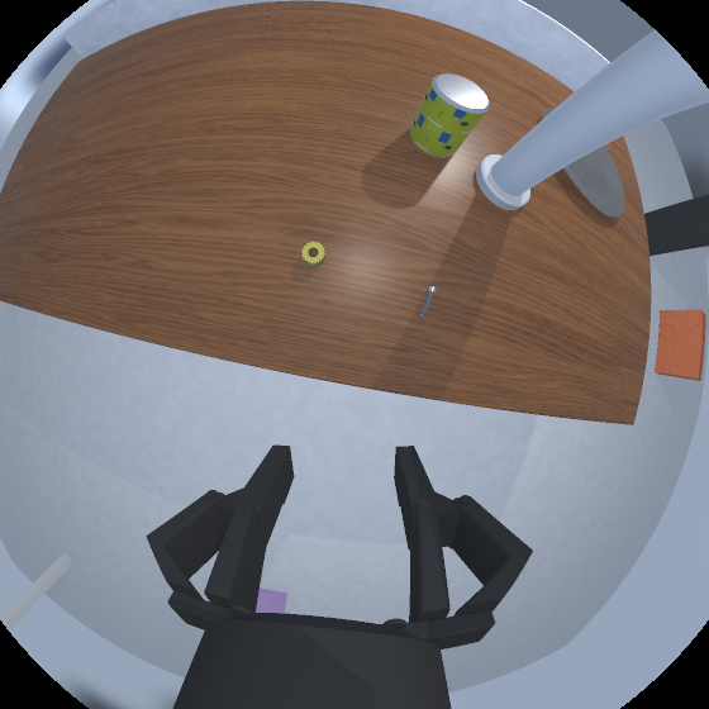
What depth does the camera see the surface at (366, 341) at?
0.317 m
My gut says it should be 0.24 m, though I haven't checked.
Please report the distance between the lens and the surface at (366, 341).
0.317 m
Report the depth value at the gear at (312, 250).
0.294 m
